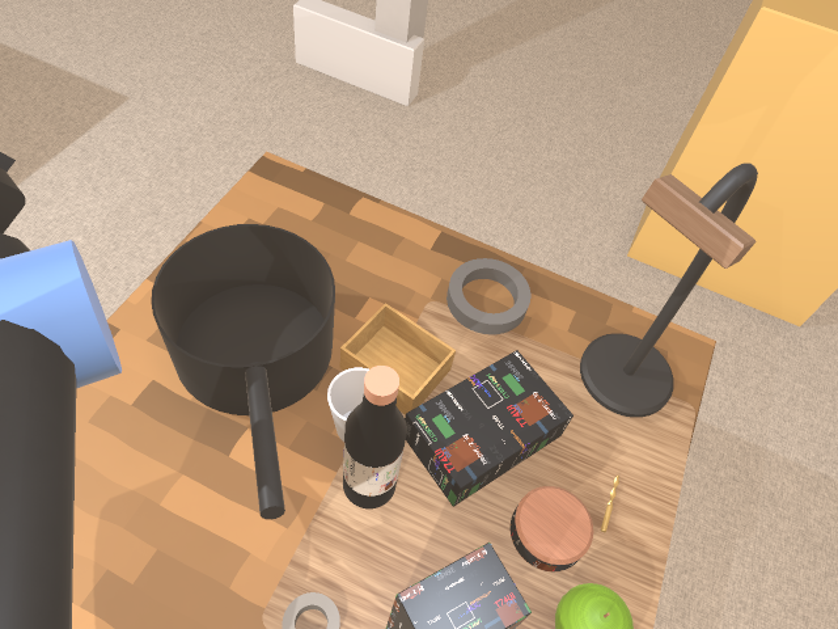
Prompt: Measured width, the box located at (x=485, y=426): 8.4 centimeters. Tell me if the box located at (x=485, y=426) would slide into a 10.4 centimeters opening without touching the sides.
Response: Yes

